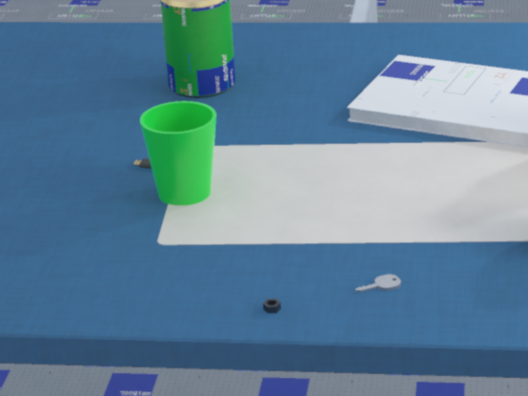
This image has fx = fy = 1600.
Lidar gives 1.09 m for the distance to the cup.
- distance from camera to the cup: 1.09 m.
